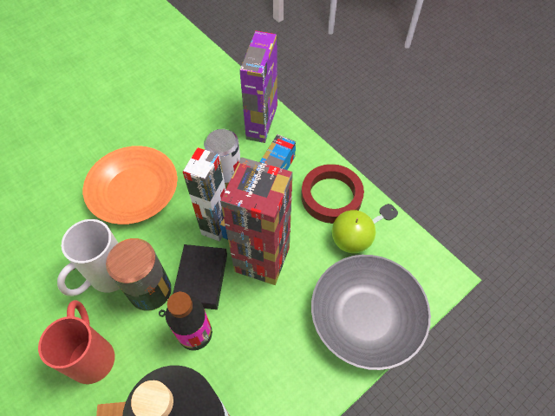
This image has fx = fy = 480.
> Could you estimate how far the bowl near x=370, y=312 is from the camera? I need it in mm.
731 mm
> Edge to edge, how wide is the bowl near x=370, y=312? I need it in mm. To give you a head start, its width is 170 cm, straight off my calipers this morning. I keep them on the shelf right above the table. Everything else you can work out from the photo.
It looks closer to 171 mm, so I'd double-check that 170 cm.
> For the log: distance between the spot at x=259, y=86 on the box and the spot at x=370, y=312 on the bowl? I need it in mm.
395 mm
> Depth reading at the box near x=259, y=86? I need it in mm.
775 mm
